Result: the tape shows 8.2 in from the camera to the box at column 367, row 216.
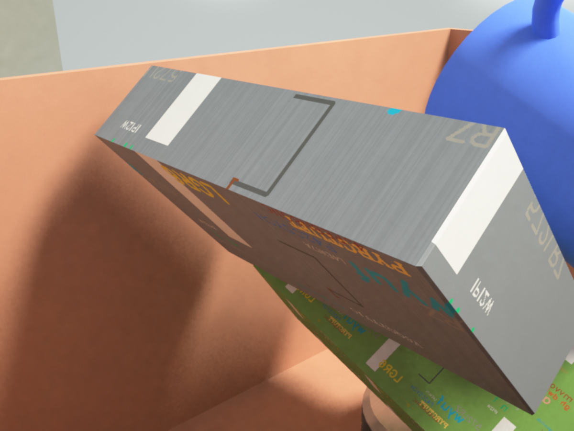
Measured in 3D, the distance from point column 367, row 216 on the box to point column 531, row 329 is 3.7 in.
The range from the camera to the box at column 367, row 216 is 8.2 in.
